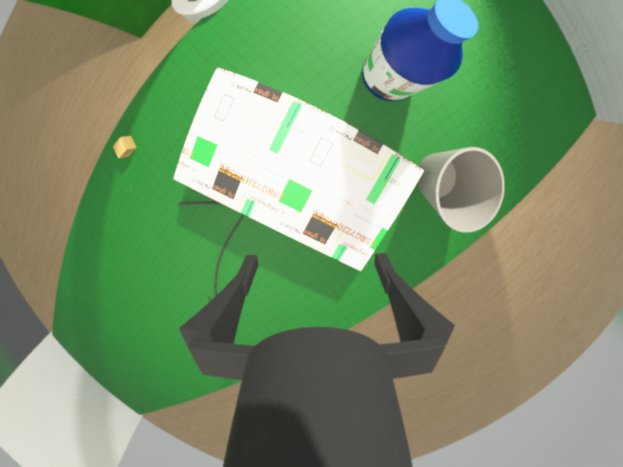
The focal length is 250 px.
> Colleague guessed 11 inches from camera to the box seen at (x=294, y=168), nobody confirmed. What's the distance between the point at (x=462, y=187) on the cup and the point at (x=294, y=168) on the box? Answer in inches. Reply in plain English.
My estimate is 8.4 inches.
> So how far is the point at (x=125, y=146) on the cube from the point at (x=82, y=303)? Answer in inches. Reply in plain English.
It's about 18.8 inches.
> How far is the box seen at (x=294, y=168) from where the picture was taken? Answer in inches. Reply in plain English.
It's 9.7 inches away.
